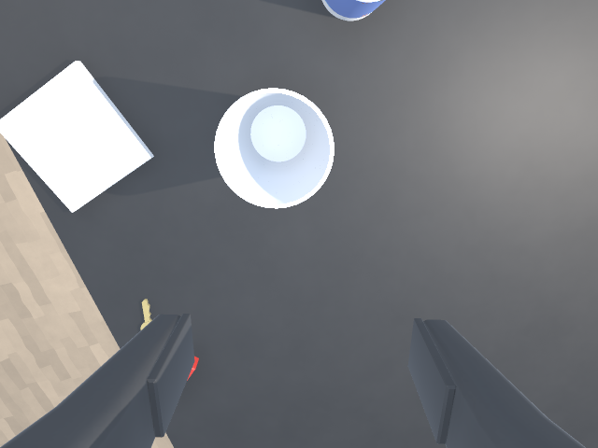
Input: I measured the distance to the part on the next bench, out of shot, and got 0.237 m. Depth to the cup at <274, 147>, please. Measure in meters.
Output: 0.362 m
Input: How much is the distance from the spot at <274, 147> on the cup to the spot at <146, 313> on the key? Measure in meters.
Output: 0.23 m
